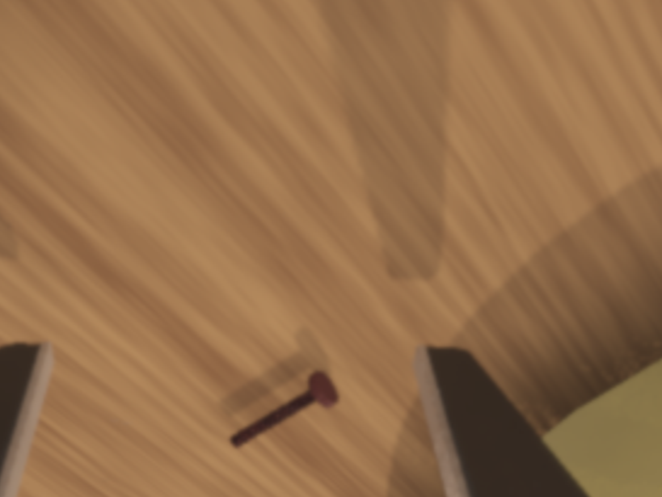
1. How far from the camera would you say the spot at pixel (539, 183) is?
Roughly 12.1 centimeters.
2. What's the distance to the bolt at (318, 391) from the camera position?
Roughly 13.5 centimeters.
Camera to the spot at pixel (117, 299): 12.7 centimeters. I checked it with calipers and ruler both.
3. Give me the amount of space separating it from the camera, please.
12.7 centimeters.
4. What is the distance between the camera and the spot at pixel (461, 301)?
Roughly 13.3 centimeters.
